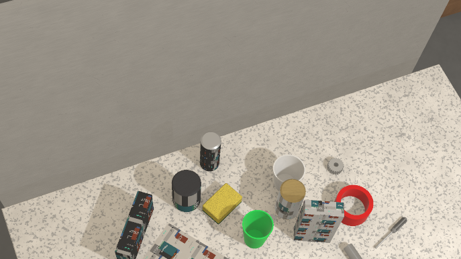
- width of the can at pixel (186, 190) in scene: 0.07 m
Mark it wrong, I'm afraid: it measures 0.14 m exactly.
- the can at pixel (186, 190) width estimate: 0.14 m
